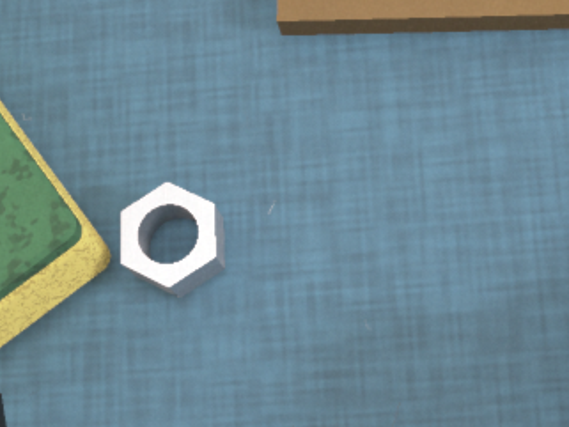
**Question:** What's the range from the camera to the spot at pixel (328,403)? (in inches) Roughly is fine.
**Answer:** Depth: 9 inches.

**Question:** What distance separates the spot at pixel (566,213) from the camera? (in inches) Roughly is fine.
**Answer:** About 10 inches.

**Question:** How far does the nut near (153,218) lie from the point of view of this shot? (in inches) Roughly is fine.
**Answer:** Approximately 10 inches.

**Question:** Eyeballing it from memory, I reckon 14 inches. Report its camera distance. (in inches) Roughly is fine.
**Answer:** Maybe 10 inches.

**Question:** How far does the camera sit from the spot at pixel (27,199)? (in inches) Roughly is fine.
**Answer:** 9 inches, roughly.

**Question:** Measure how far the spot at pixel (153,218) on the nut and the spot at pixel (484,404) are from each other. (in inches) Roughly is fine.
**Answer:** Estimated: 3 inches.

